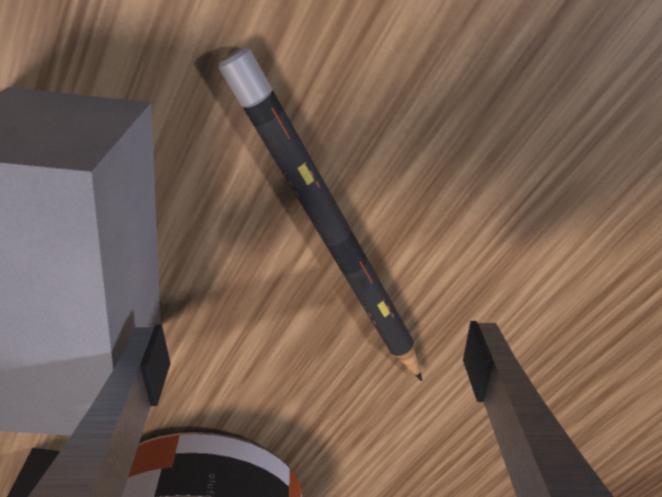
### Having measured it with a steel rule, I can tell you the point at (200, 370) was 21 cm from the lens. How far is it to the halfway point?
10.5 cm

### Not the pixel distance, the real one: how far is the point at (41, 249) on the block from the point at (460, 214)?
12.7 cm

